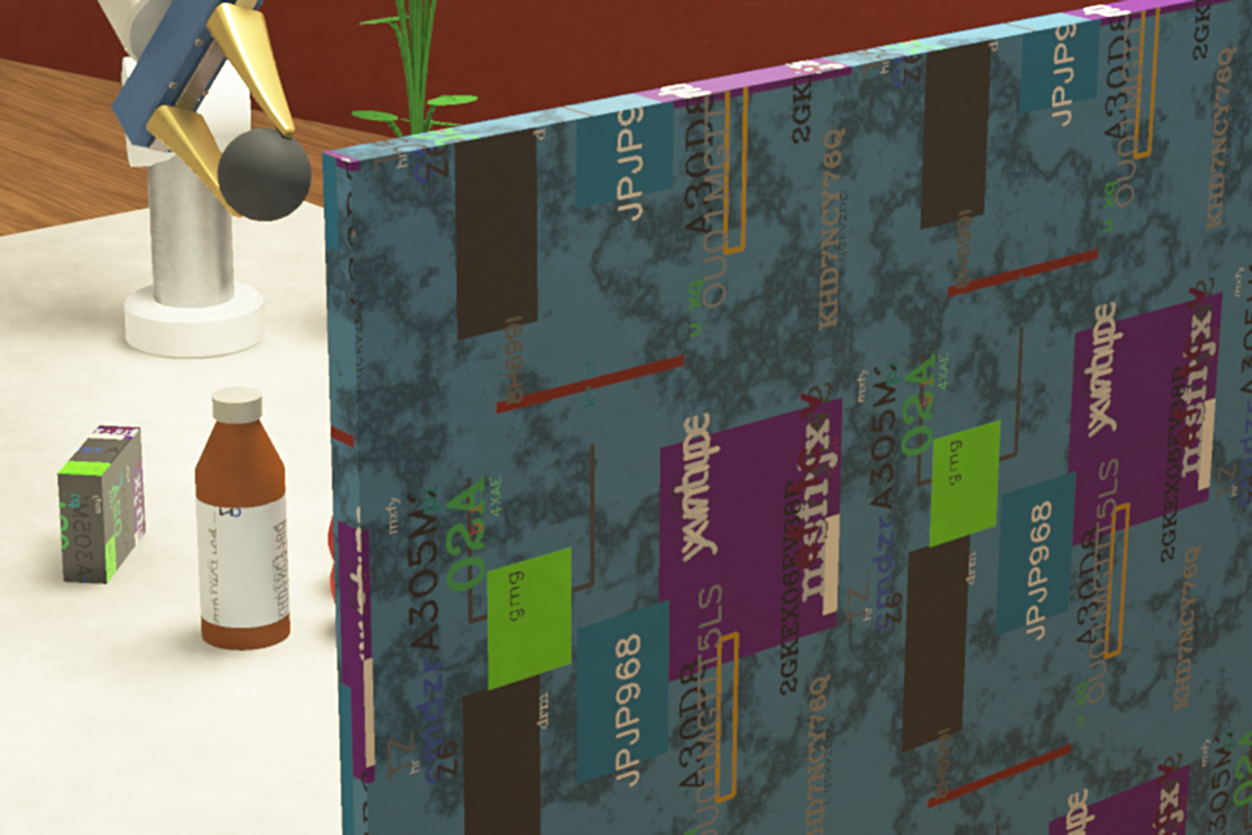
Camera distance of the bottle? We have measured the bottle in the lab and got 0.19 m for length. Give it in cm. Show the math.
True span = 19.0 cm (given)
Opposite edges: (237, 386), (245, 650)
Apparent span = √((245 − 237)² + (650 − 386)²) = 264 px
Focal length ≈ 3150 px
Distance from the camera = focal length × true span / apparent span = 3150 × 19.0 / 264 = 226.7 cm
